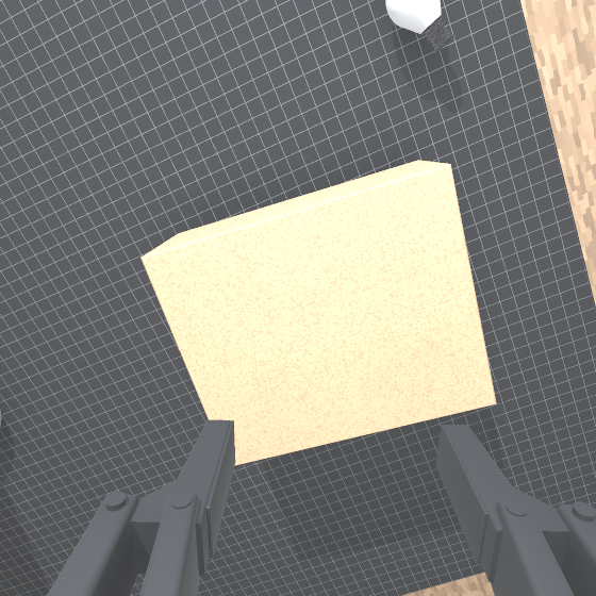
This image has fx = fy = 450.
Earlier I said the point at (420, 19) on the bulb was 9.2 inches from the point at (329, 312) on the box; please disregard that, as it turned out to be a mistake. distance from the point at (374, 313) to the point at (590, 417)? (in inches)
9 inches
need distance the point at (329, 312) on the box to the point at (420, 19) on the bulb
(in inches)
6.7 inches
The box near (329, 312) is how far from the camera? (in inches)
10 inches
